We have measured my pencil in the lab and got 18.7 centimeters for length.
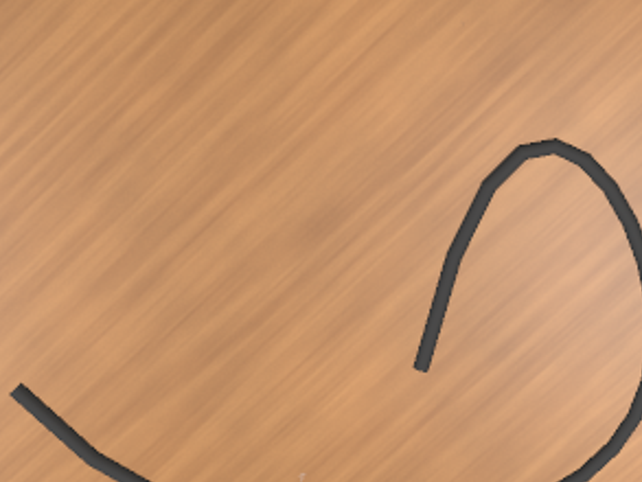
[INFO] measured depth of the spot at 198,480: 35.7 centimeters
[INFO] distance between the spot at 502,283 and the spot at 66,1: 17.7 centimeters
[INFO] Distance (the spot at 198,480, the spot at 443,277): 12 centimeters
